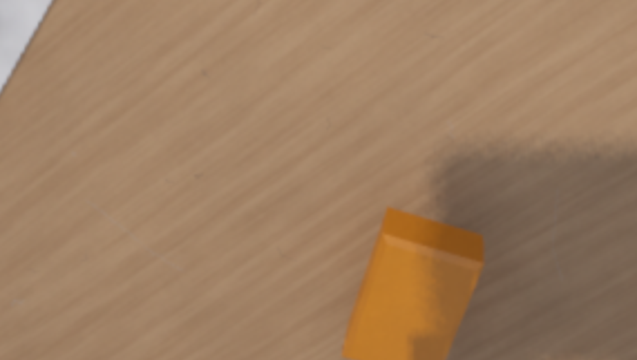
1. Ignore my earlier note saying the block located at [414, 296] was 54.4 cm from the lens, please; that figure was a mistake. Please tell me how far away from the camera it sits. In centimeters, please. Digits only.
20
